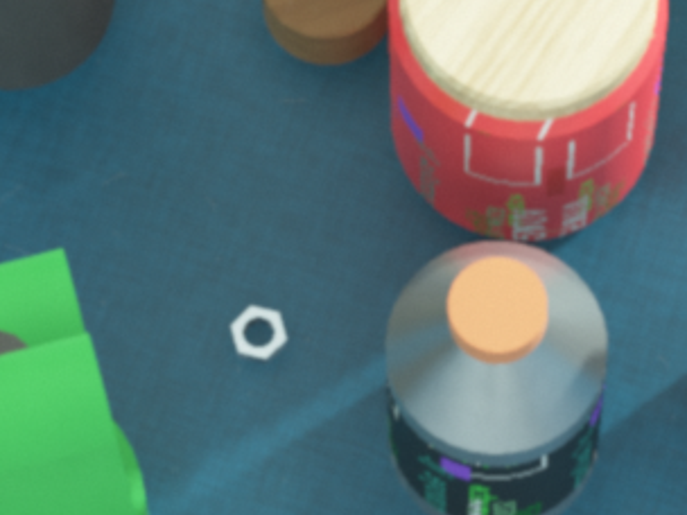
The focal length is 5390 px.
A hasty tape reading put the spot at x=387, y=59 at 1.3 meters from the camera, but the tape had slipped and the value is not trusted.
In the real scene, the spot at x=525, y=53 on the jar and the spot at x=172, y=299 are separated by 0.2 meters, point to point.
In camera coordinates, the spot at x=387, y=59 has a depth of 1.8 meters.
